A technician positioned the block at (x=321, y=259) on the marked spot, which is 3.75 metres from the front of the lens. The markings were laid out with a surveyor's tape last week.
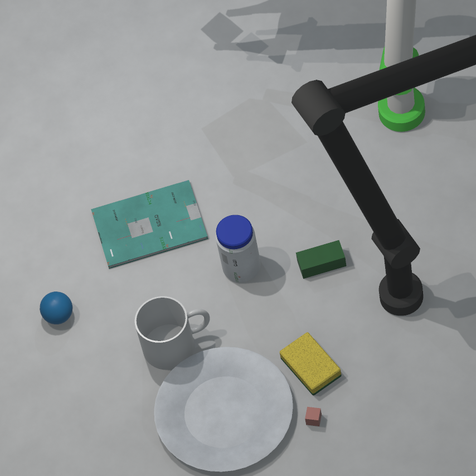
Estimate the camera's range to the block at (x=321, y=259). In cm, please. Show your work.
Depth = 375.0 cm (given)
Answer: 375.0 cm
